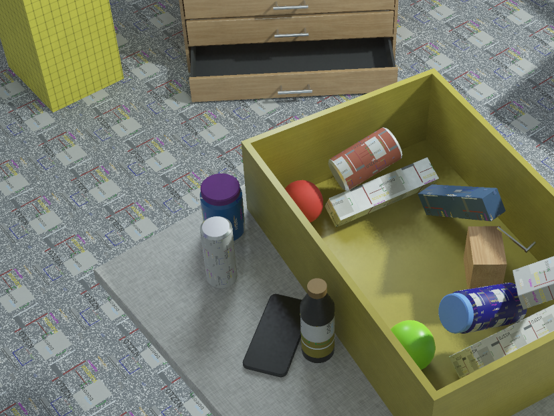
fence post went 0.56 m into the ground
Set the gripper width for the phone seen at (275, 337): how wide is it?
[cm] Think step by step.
Depth ≈ 168.2 cm
Edge pixels: (257, 327), (298, 343)
Size in the image = √((298 − 257)² + (343 − 327)²) = 44 px
Focal length ≈ 1020 px
Actual size = depth × size in the image ÷ focal length = 168.2 × 44 ÷ 1020 = 7.3 cm
